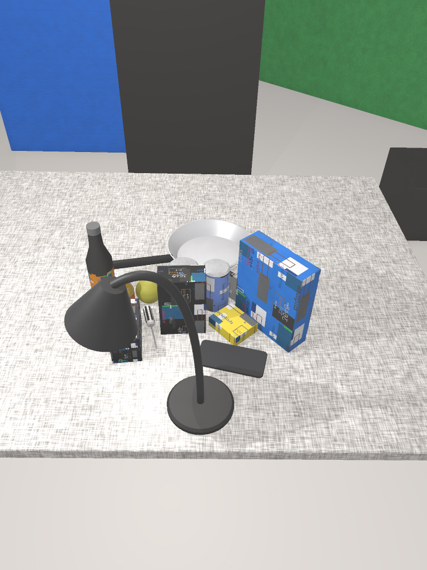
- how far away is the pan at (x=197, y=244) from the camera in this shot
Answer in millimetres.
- 1365 millimetres.
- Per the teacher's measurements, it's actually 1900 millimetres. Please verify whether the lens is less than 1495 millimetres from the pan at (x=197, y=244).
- No.
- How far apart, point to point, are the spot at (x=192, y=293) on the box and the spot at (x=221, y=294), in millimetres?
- 166 millimetres.
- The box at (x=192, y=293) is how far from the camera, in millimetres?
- 1426 millimetres.
